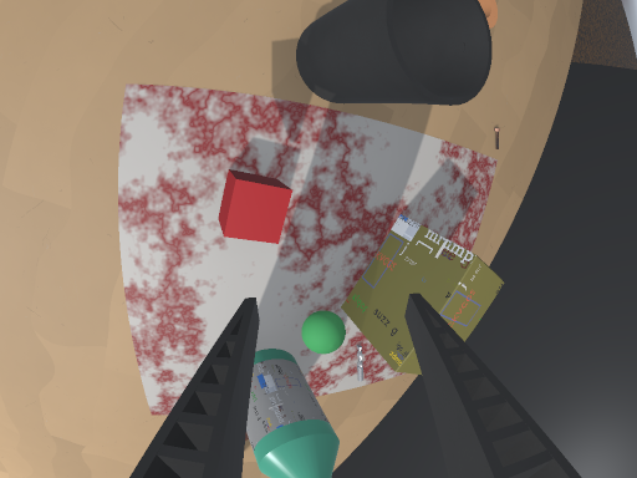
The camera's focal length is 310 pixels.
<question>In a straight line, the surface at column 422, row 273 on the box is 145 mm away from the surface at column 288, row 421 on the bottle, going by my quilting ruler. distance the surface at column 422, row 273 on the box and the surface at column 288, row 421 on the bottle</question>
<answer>From what you told me, 145 mm.</answer>
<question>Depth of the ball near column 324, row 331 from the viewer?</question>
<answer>233 mm from the camera.</answer>
